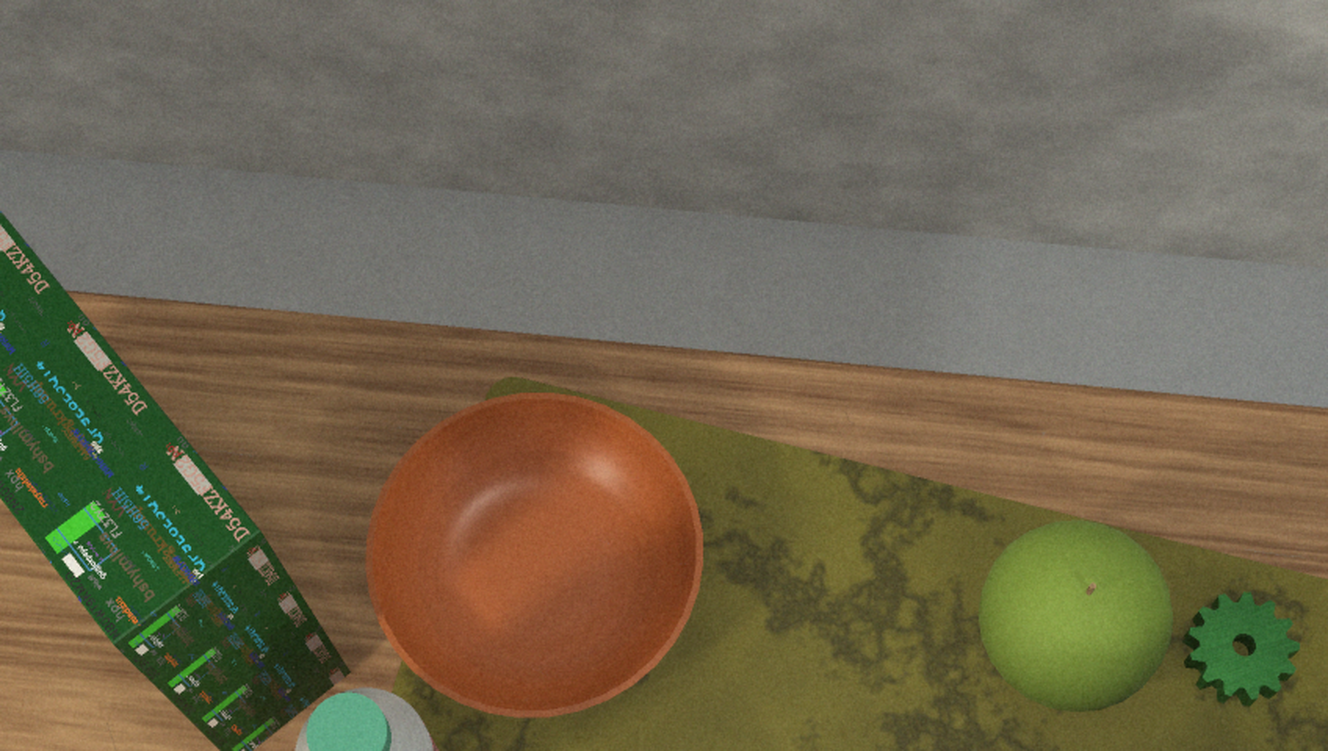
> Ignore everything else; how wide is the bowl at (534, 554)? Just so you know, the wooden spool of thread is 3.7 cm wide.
My estimate is 14.4 cm.
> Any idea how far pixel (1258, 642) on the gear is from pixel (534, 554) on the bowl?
Roughly 31.4 cm.
